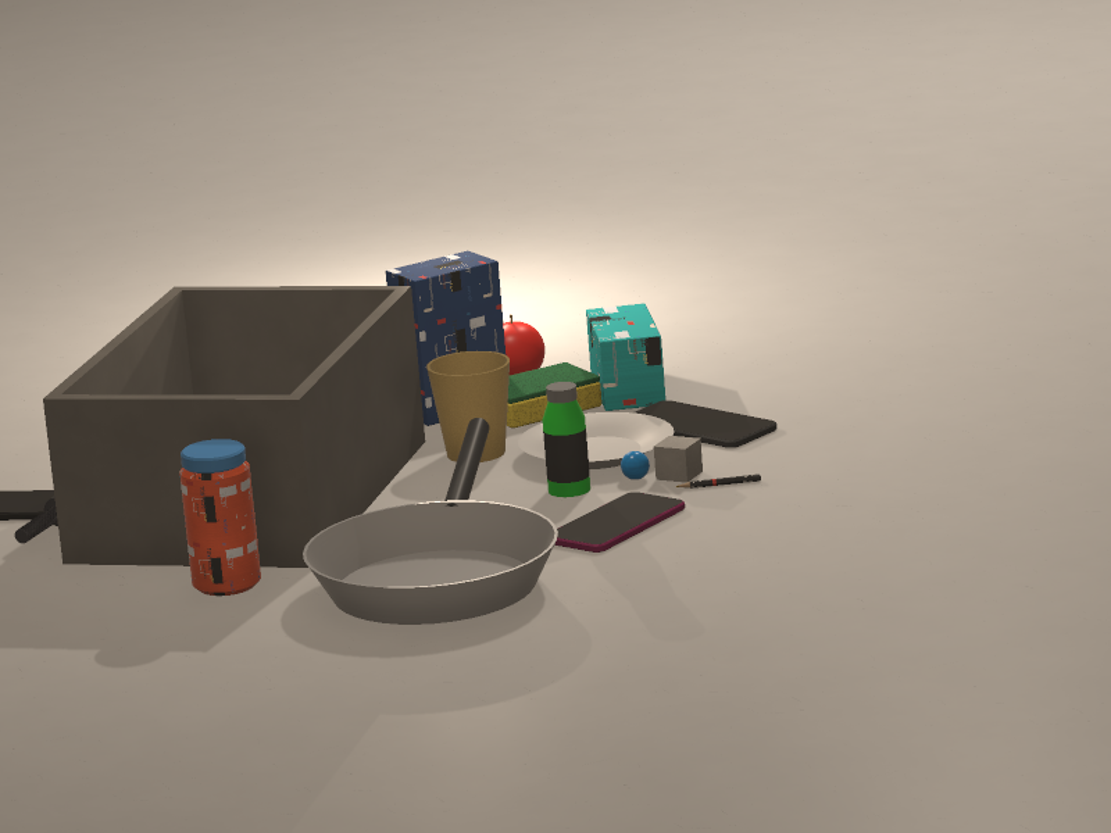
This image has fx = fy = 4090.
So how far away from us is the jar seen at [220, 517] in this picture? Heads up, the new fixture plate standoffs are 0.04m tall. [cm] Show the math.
Actual size ≈ 14.6 cm
Endpoints: (211, 441), (228, 594)
Apparent size = sqrt((228 - 211)^2 + (594 - 441)^2) = 154 px
Depth = focal length * actual size / apparent size = 4090 * 14.6 / 154 = 387.8 cm
